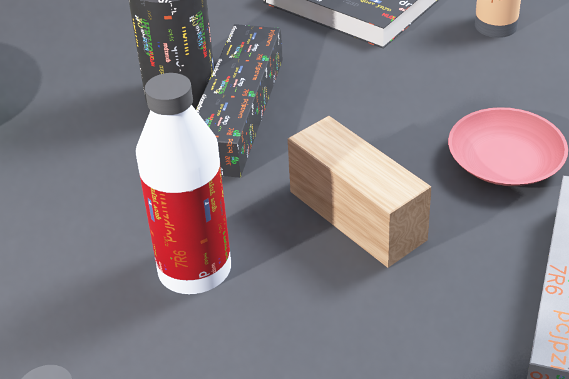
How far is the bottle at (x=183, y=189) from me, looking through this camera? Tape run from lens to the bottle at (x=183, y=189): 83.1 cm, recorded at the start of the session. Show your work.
Distance from the camera = 83.1 cm (your figure)
So the depth is 83.1 cm.
